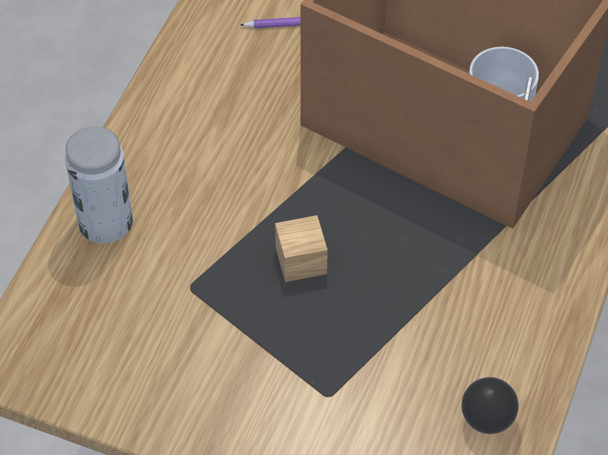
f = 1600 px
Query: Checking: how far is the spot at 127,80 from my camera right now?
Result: around 9.8 ft
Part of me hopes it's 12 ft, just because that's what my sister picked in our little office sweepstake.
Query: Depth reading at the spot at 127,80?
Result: around 9.8 ft
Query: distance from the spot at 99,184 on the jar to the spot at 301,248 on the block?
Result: around 0.8 ft
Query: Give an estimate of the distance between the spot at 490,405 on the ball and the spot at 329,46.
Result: around 1.5 ft
